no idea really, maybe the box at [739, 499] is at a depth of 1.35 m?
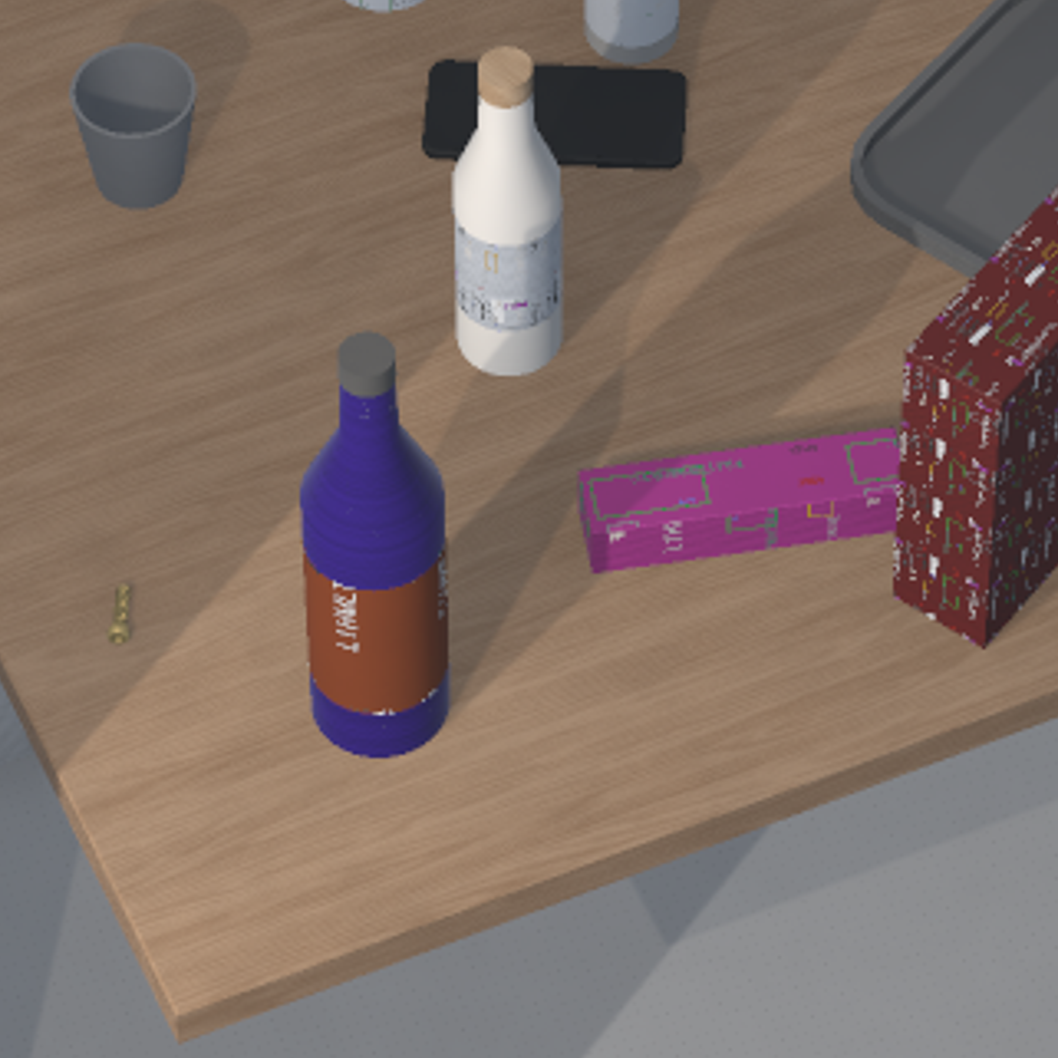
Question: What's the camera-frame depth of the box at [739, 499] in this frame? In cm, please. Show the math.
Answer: Physical span ≈ 17.8 cm
Edge pixels: (581, 522), (897, 479)
Span in pixels = √((897 - 581)² + (522 - 479)²) = 319 px
Focal length ≈ 7140 px
Depth = focal length × physical span / span in pixels = 7140 × 17.8 / 319 = 398.4 cm
